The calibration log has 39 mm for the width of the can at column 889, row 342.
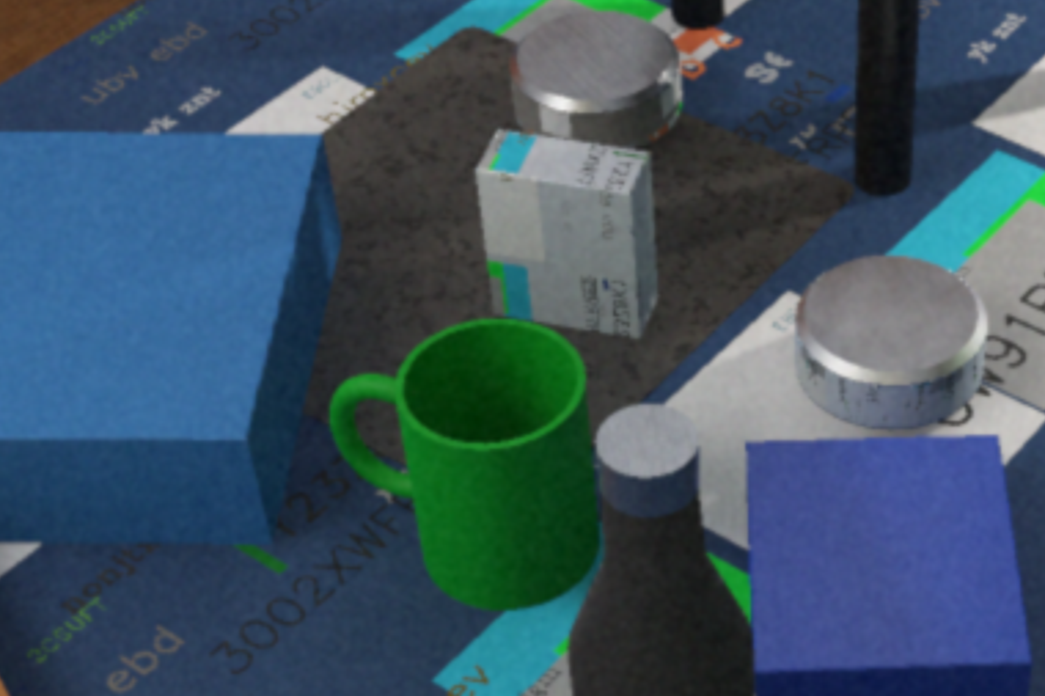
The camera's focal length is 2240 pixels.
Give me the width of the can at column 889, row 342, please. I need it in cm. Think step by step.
Actual size ≈ 3.9 cm (your figure)
There's nothing to calculate: the width is 3.9 cm.
